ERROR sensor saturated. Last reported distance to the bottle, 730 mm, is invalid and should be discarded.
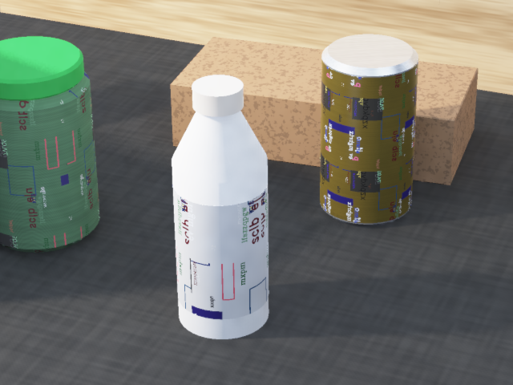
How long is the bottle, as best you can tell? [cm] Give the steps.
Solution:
Depth ≈ 85.4 cm
Edge pixels: (218, 74), (222, 338)
Span in pixels = √((222 - 218)² + (338 - 74)²) = 264 px
Focal length ≈ 1410 px
Actual span = depth × span in pixels / focal length = 85.4 × 264 / 1410 = 16.0 cm
